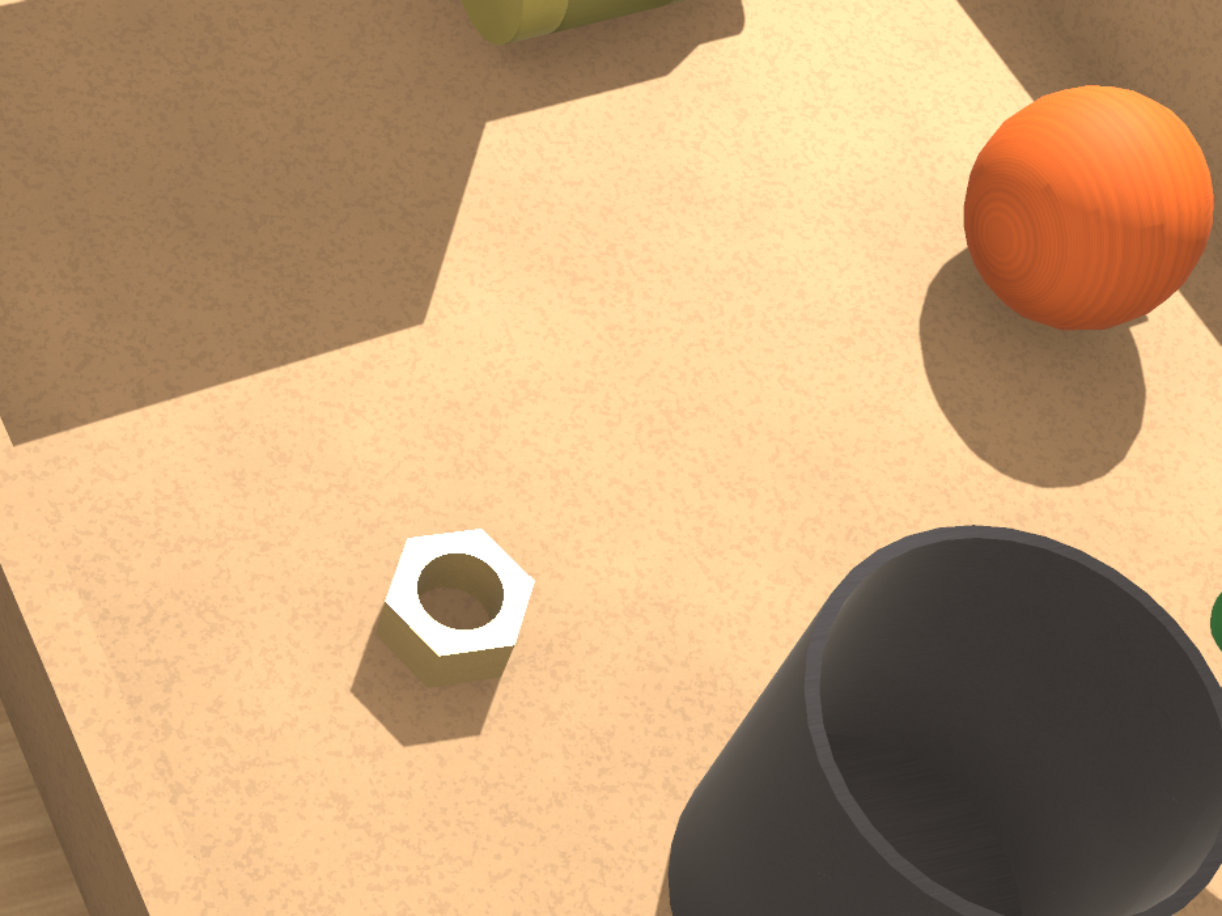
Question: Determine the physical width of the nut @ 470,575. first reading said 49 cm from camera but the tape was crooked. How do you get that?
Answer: Depth: about 45.1 cm
Opposite edges: (390, 586), (519, 629)
Span in the image = sqrt((519 - 390)^2 + (629 - 586)^2) = 136 px
Focal length: about 1920 px
True span = depth * span in the image / focal length = 45.1 * 136 / 1920 = 3.2 cm
